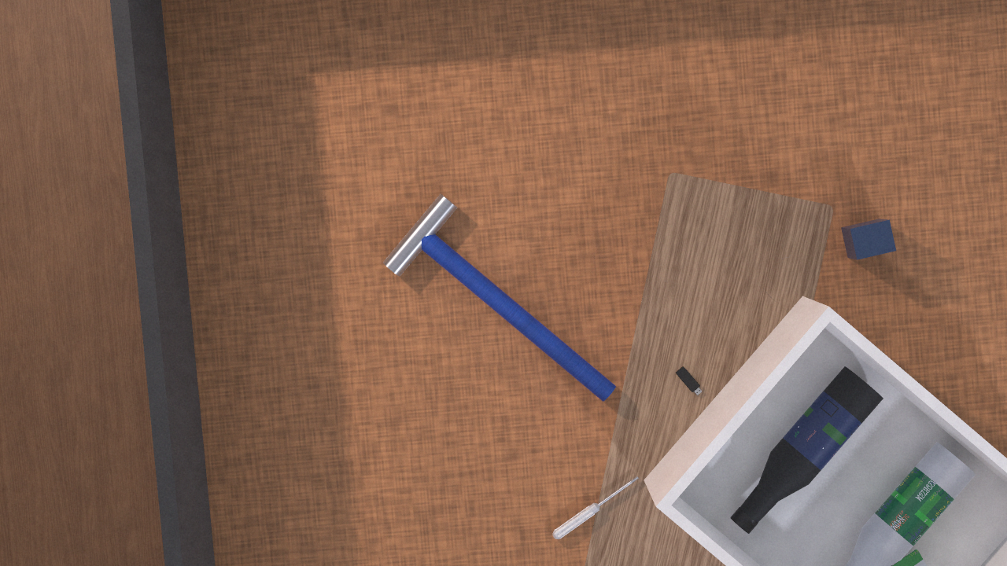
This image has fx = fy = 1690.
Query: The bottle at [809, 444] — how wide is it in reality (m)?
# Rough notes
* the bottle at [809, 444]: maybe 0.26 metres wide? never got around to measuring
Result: 0.06 metres
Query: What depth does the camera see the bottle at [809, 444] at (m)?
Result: 2.02 metres
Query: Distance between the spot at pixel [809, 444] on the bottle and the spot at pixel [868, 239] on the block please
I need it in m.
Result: 0.26 metres
